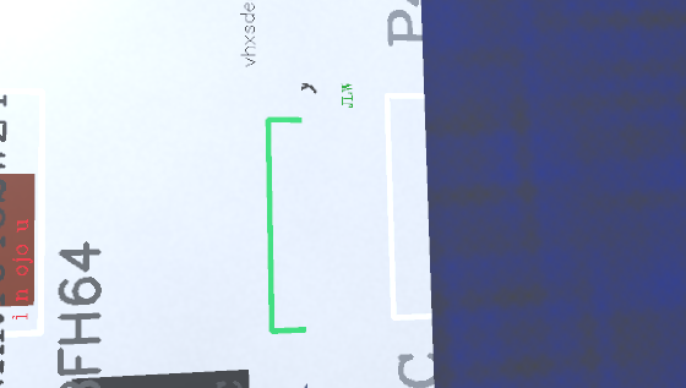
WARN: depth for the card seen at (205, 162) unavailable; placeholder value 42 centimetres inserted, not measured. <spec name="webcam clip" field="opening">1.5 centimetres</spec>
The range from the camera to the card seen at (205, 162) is 9.7 centimetres.
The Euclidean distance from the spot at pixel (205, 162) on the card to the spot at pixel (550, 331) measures 5 centimetres.
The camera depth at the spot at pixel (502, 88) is 10.7 centimetres.
